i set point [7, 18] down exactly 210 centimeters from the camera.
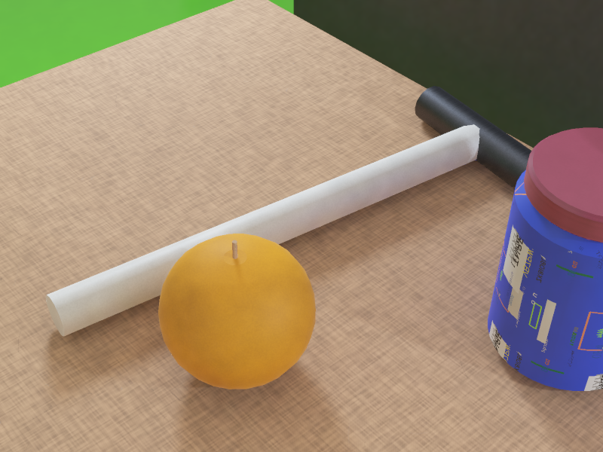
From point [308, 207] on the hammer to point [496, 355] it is 14.3 centimeters.
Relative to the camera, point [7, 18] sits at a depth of 210 centimeters.
